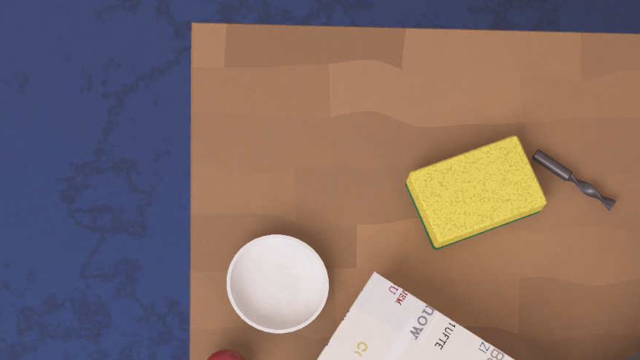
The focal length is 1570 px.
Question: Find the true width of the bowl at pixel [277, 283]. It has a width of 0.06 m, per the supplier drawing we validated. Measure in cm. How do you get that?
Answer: True size ≈ 6.0 cm (as stated)
So the width is 6.0 cm.
